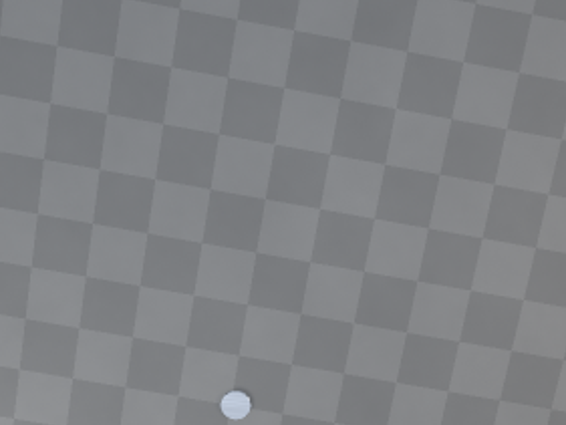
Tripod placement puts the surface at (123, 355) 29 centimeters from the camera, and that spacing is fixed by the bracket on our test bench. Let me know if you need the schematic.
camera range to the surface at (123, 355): 29 centimeters
